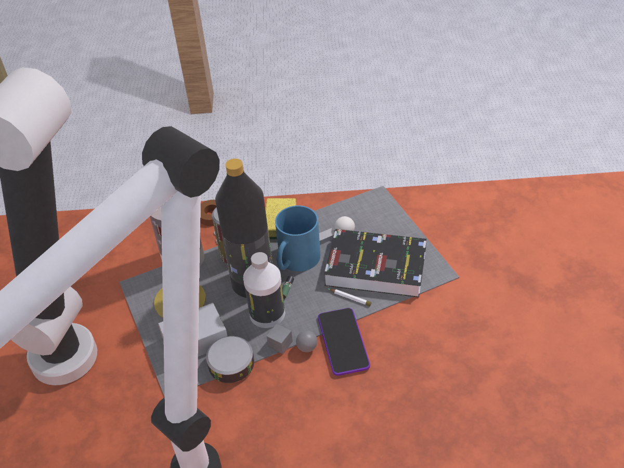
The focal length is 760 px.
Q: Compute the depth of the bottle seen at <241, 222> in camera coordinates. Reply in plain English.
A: 136.9 cm.
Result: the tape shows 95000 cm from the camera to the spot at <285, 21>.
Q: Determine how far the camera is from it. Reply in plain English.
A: About 383.8 cm, going by the photo. Is 95000 cm a typo?
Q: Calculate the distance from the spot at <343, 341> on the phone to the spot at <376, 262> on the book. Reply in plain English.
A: approx 18.8 cm
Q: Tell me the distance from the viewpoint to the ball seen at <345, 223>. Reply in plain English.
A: Estimated at 159.7 cm.
